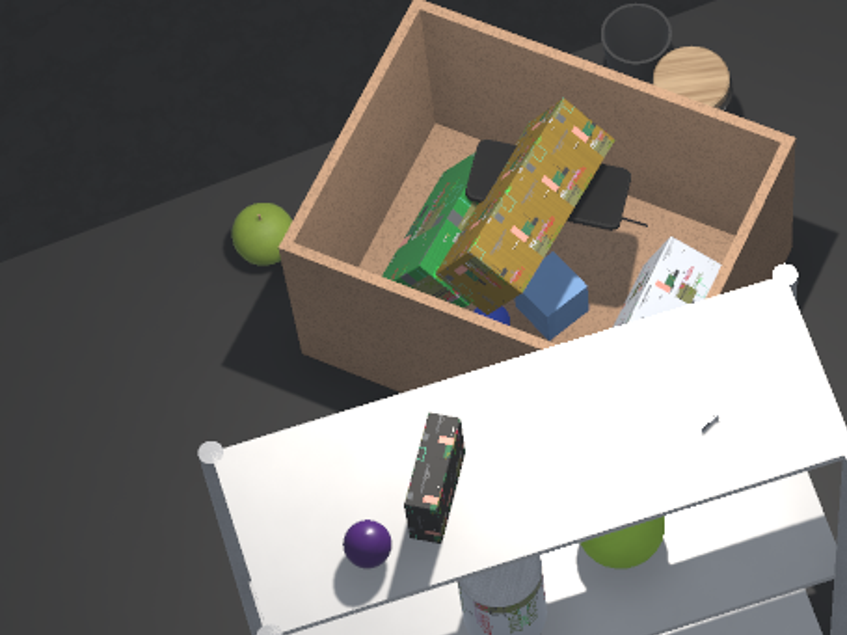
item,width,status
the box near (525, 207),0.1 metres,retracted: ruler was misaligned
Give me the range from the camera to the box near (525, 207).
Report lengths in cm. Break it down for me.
Real size ~ 7.6 cm
Opposite edges: (493, 186), (561, 228)
Size in pixels = sqrt((561 - 493)**2 + (228 - 186)**2) = 80 px
Focal length ~ 3700 px
Depth = focal length * real size / size in pixels = 3700 * 7.6 / 80 = 351.5 cm
